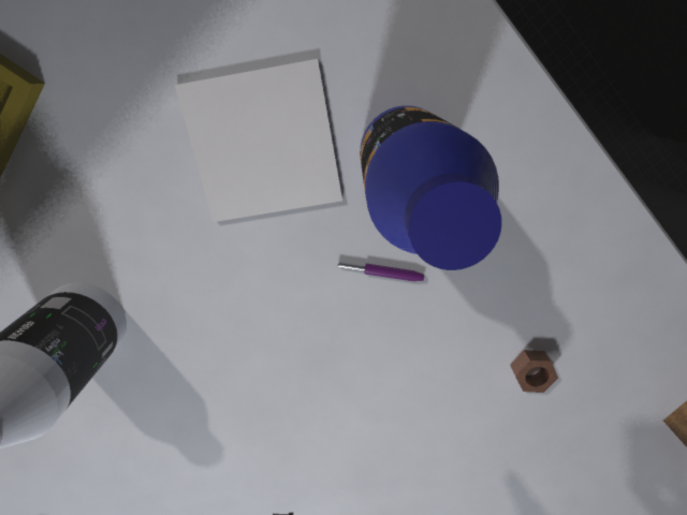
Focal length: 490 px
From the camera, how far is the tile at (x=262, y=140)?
29.1 cm

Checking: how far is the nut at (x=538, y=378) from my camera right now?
35 cm

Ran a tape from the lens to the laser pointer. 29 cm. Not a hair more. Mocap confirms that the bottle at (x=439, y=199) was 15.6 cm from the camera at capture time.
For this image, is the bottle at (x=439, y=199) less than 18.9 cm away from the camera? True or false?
True

